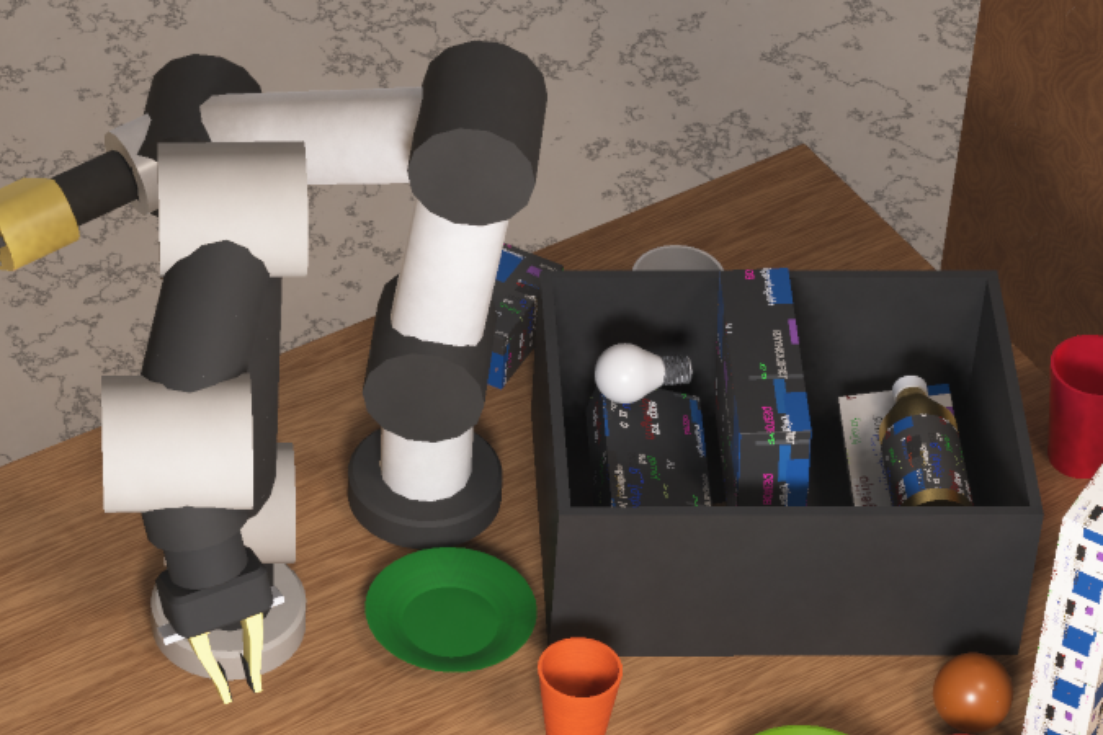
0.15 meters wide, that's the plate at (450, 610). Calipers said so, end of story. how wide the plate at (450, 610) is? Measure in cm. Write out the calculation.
Physical size: about 15.0 cm (from the question)
So the width is 15.0 cm.
